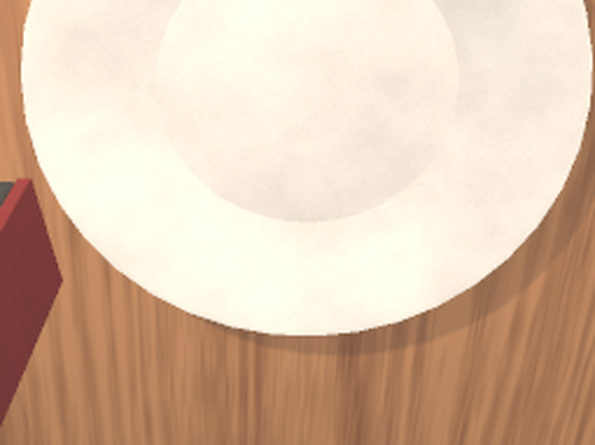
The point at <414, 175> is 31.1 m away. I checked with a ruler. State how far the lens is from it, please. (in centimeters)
Roughly 31.1 cm. The 31.1 m figure must have the wrong number or unit.
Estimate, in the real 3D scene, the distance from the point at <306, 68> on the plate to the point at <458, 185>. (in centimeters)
~8.1 cm
